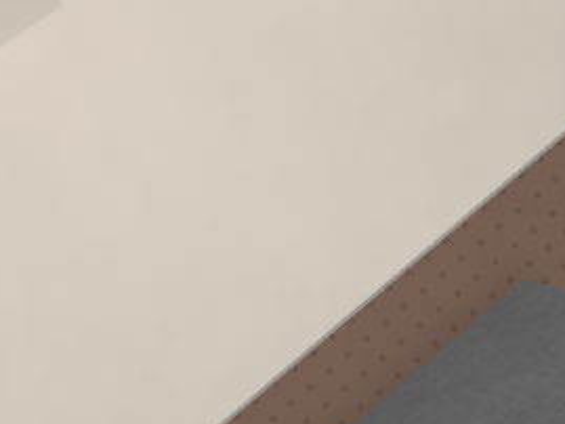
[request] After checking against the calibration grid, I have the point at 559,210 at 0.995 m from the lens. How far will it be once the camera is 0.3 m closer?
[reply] 0.695 m
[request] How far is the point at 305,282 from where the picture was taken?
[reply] roughly 0.274 m
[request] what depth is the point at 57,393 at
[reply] roughly 0.264 m
